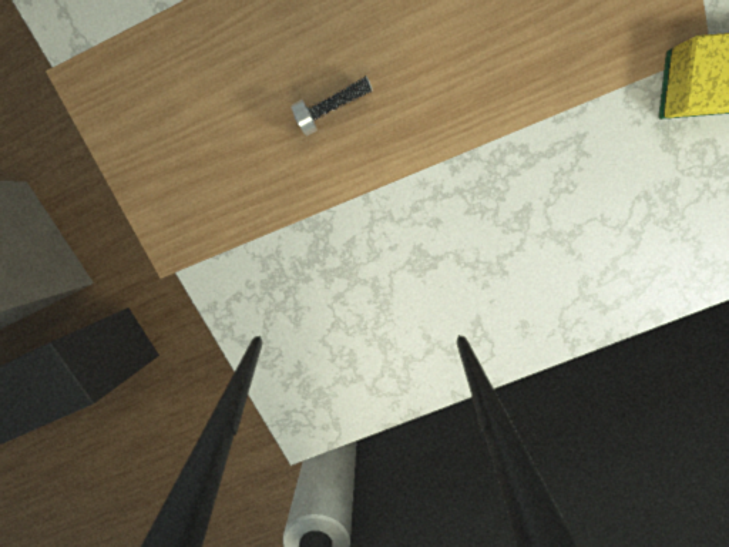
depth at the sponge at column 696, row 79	11 inches
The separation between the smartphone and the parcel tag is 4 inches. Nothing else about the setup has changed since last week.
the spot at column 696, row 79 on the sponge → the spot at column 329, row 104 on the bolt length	13 inches
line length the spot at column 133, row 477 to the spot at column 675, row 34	80 inches
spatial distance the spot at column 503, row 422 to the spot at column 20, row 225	60 inches
